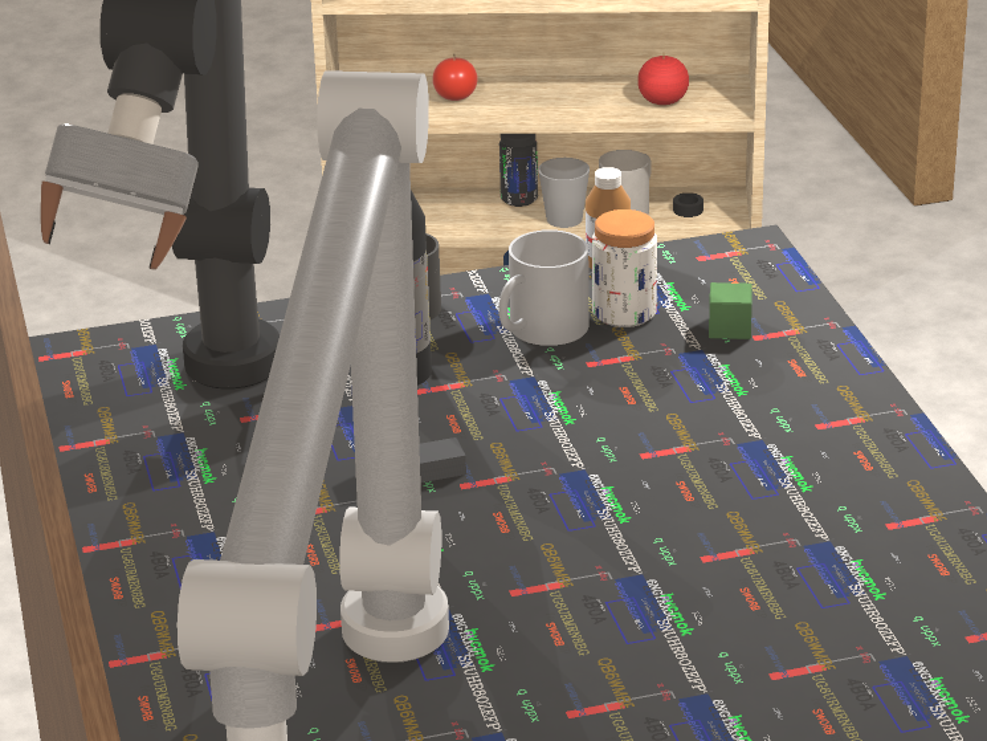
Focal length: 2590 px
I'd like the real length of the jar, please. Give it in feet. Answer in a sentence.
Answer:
The true length of the jar, not its pixel size, is 0.4 ft.
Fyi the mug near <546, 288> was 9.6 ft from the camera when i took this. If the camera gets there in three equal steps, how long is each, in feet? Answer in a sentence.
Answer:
Going by the figure you gave, it's 3.2 ft.
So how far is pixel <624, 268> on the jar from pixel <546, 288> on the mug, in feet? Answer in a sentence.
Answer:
Measured point to point, pixel <624, 268> on the jar and pixel <546, 288> on the mug are 0.3 ft apart.
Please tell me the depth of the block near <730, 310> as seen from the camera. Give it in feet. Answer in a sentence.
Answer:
The depth of the block near <730, 310> is 9.7 ft.
